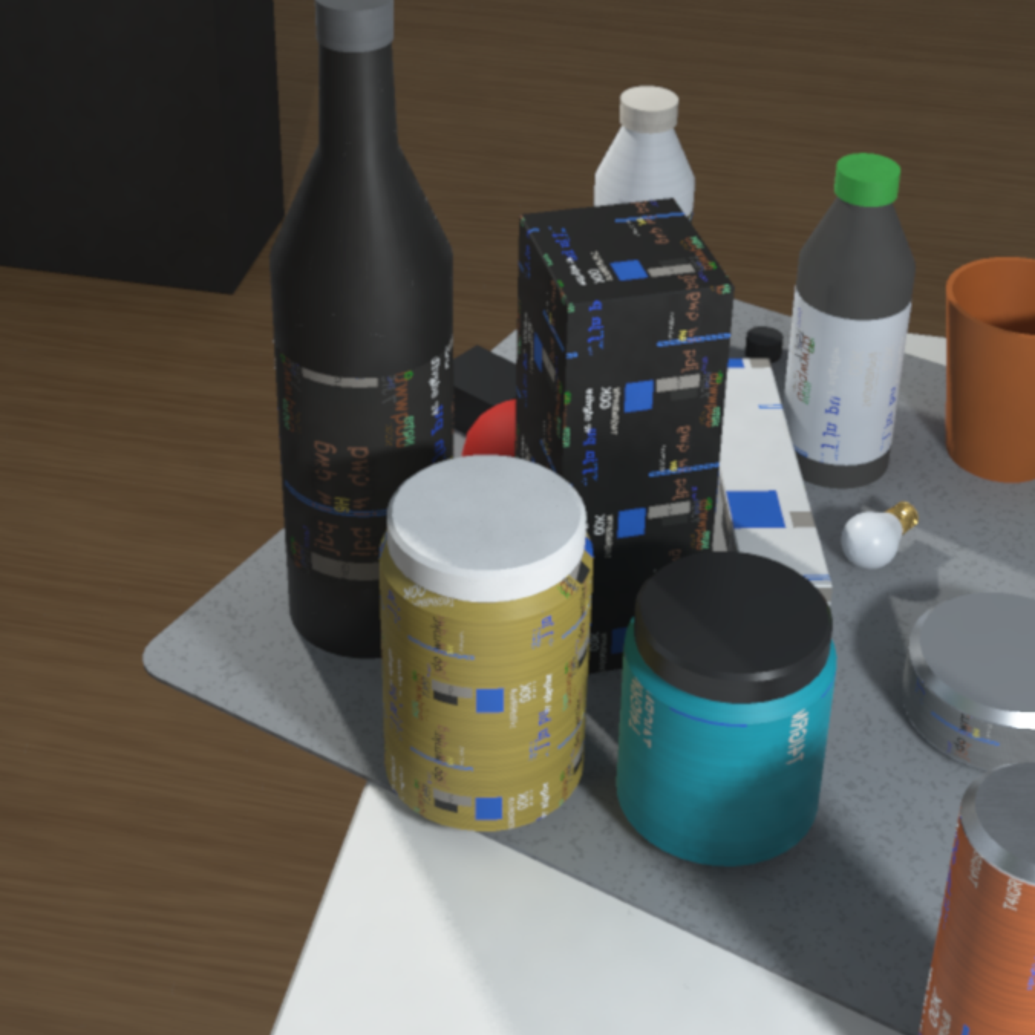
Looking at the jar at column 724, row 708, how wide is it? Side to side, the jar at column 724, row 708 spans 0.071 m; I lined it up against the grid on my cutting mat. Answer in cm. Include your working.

Real size = 7.1 cm (your figure)
So the width is 7.1 cm.
